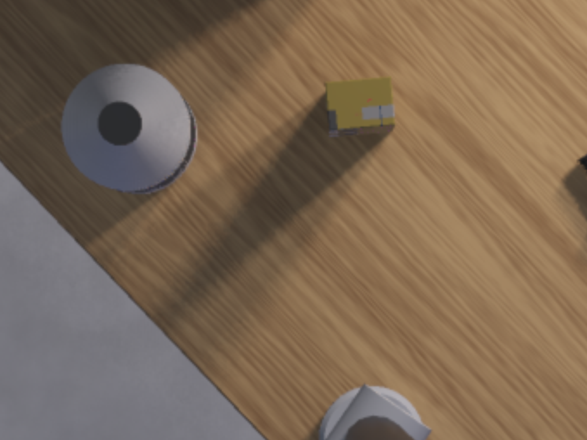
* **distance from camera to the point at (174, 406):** 14.5 feet
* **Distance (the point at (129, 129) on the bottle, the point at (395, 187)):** 1.2 feet
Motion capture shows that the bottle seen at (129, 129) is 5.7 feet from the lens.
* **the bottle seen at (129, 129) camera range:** 5.7 feet
